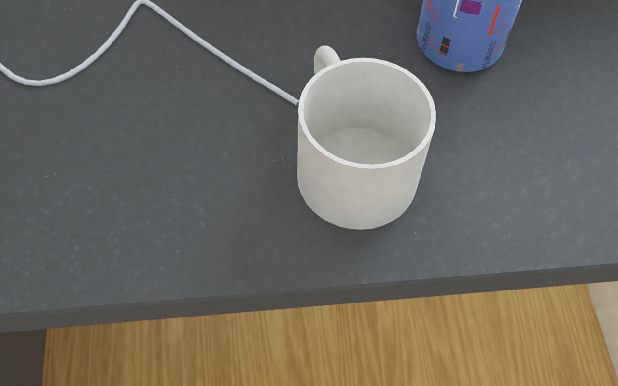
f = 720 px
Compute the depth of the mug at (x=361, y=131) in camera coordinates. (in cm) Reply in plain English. In camera coordinates, the mug at (x=361, y=131) has a depth of 53.3 cm.
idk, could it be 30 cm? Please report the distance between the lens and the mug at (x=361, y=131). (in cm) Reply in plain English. Seen from the camera, the mug at (x=361, y=131) lies at a depth of 53.3 cm.
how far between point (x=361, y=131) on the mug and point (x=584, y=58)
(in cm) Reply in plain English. Between point (x=361, y=131) on the mug and point (x=584, y=58), the distance is 19.9 cm.
